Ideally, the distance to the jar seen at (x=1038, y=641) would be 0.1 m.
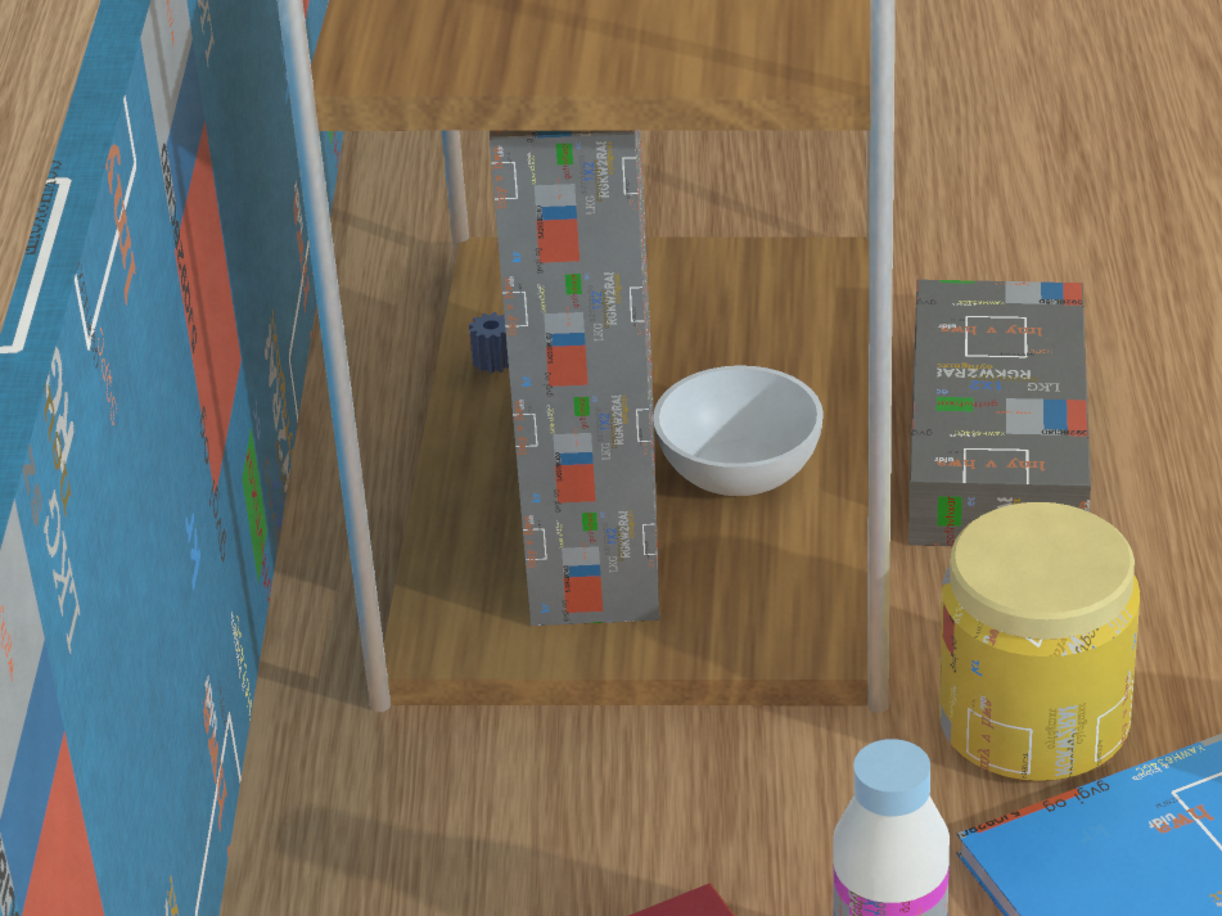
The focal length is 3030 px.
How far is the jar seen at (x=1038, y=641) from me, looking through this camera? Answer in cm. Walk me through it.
True span: about 12.4 cm
Edges: (1033, 780), (1044, 503)
Span in pixels = sqrt((1044 - 1033)^2 + (780 - 503)^2) = 277 px
Distance = focal length * true span / span in pixels = 3030 * 12.4 / 277 = 135.6 cm
